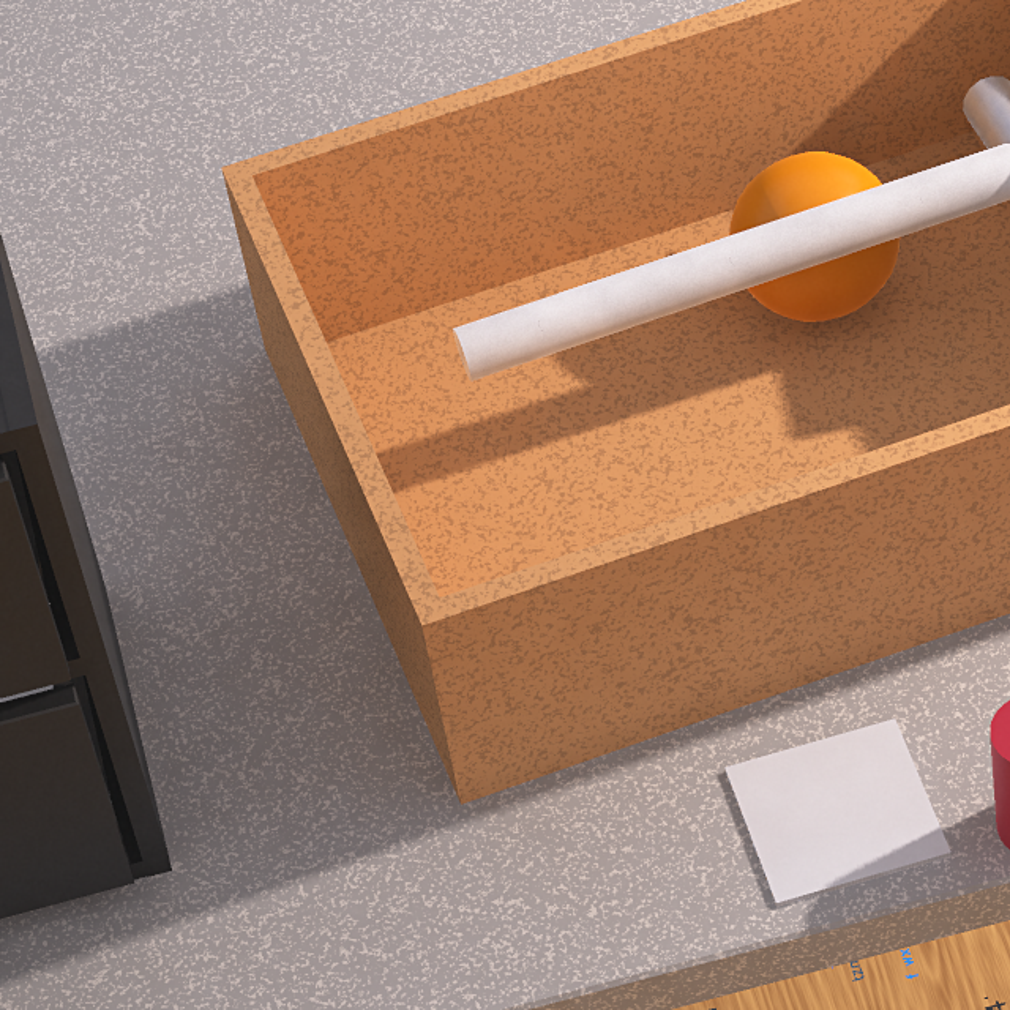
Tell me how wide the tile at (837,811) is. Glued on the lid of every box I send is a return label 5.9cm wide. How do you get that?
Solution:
Depth ≈ 189.2 cm
Opposite edges: (750, 837), (922, 787)
Size in pixels = √((922 - 750)² + (837 - 787)²) = 179 px
Focal length ≈ 4440 px
Actual size = depth · size in pixels / focal length = 189.2 · 179 / 4440 = 7.6 cm
